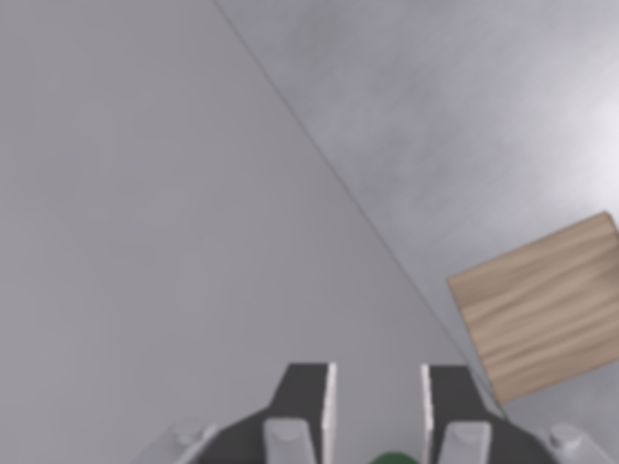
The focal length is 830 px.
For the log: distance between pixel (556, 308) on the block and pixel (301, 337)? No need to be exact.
0.84 metres
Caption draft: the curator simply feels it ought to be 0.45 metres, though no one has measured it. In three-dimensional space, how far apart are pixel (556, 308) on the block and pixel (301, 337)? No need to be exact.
0.84 metres
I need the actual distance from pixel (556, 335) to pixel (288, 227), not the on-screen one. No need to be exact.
0.84 metres
